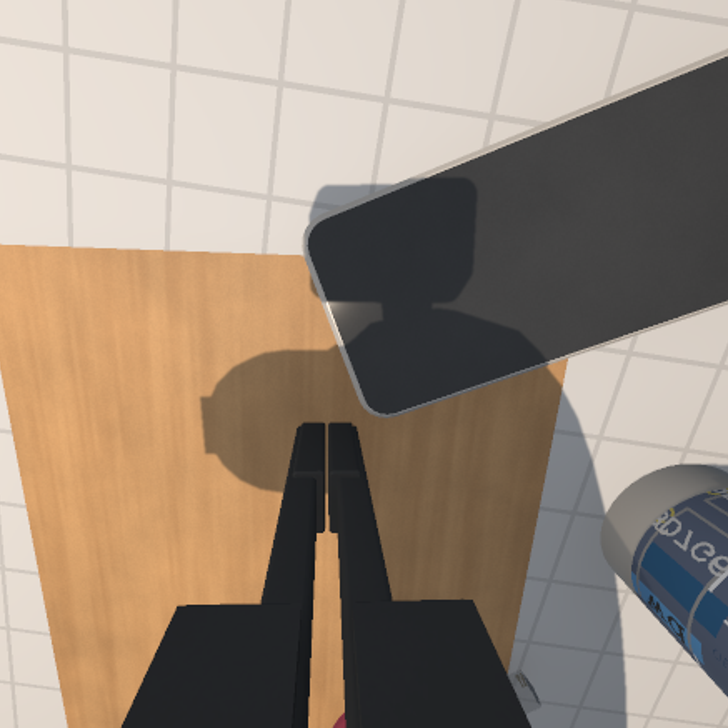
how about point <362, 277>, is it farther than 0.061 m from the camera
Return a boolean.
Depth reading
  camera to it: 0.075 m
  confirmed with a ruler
True

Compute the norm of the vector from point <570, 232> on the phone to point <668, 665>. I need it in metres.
~0.143 m

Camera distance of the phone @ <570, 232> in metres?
~0.076 m

